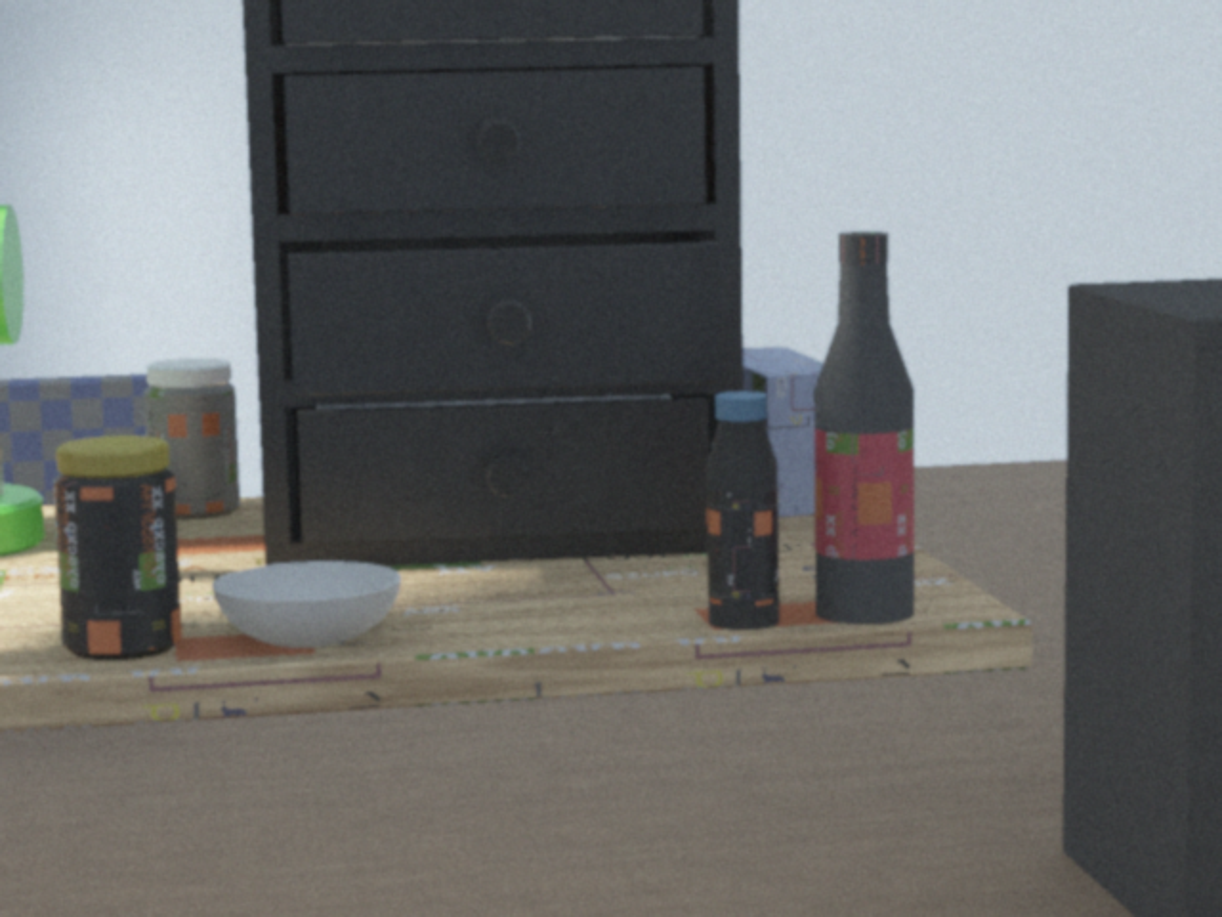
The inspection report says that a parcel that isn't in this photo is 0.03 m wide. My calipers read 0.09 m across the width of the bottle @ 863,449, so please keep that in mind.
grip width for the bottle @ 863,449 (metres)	0.09
